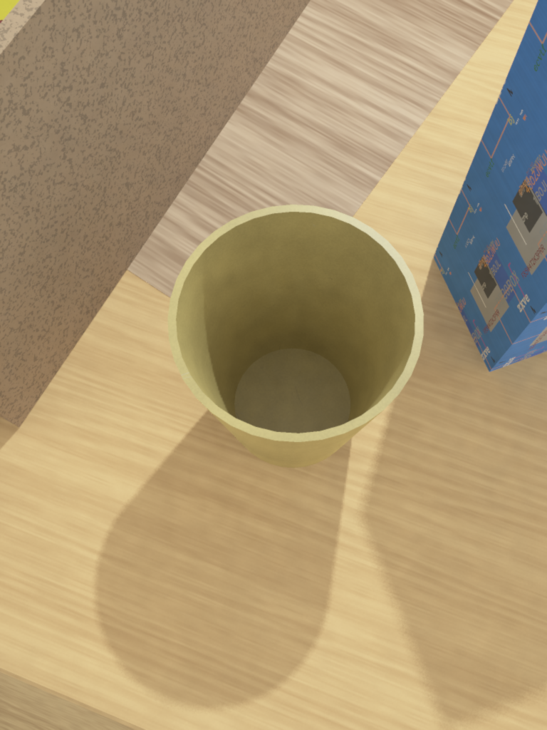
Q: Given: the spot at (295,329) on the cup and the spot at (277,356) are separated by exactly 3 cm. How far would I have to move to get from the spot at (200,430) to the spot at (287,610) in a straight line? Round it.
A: It comes to 12 cm.
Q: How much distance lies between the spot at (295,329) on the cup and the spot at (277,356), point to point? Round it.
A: I get 3 cm.
